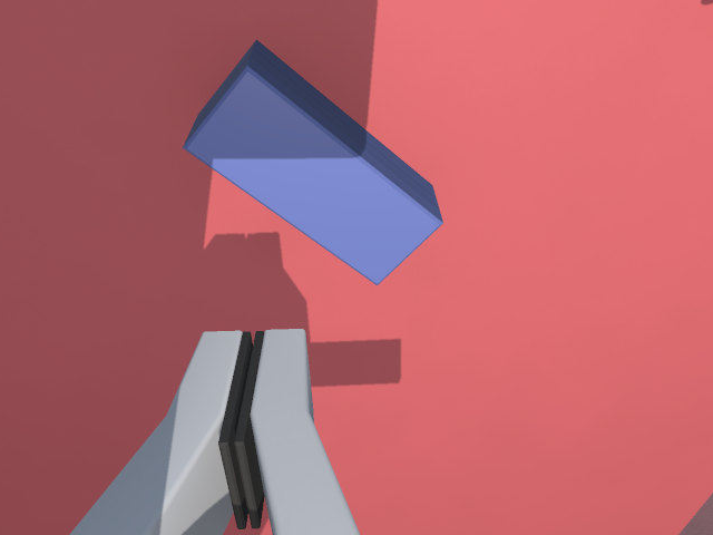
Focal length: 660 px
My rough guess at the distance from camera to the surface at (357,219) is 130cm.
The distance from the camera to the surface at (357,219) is 19.5cm.
